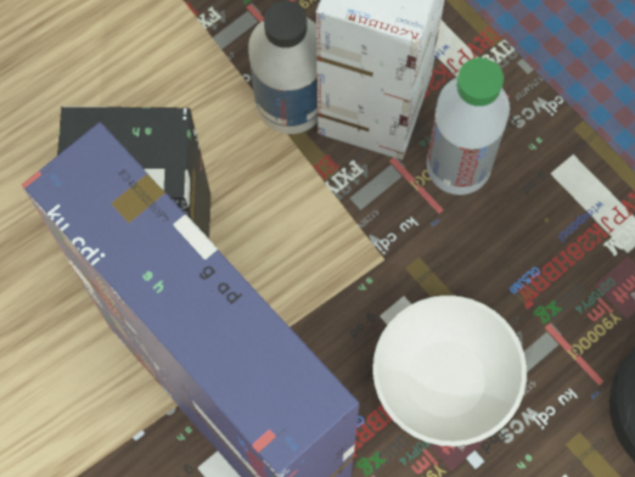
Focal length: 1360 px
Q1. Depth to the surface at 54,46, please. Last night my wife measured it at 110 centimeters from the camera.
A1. 110 centimeters.

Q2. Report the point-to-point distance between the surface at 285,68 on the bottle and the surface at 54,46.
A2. 23.1 centimeters.

